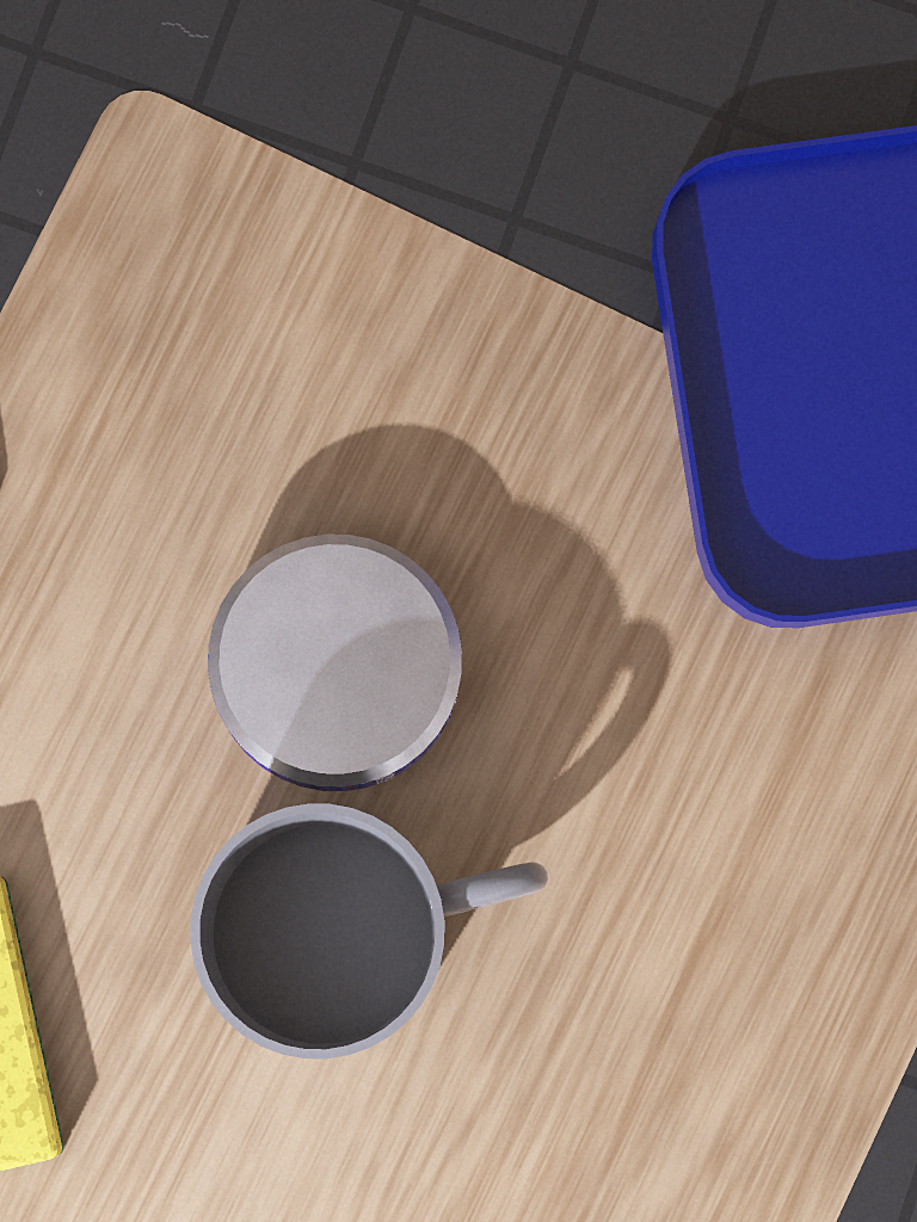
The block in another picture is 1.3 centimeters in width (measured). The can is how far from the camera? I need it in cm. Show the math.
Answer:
Physical size: about 8.4 cm
Opposite edges: (208, 662), (461, 662)
Apparent size = 461 - 208 = 253 px
Focal length: about 3200 px
Distance from the camera = focal length * physical size / apparent size = 3200 * 8.4 / 253 = 106.2 cm
